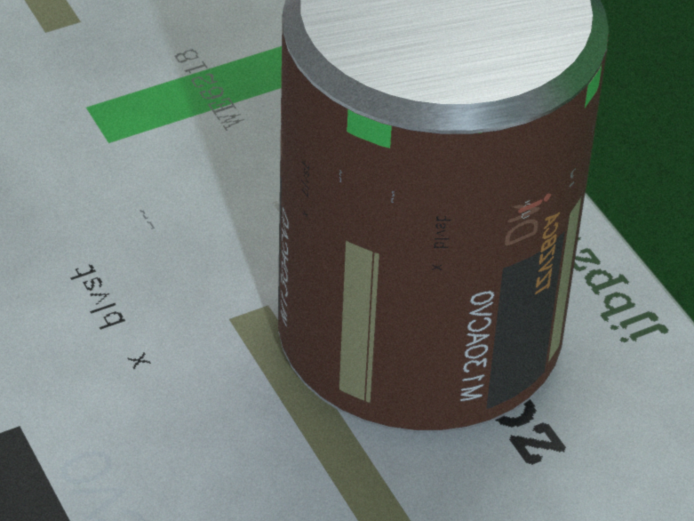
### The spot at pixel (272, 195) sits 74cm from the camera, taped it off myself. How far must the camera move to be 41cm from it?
33cm

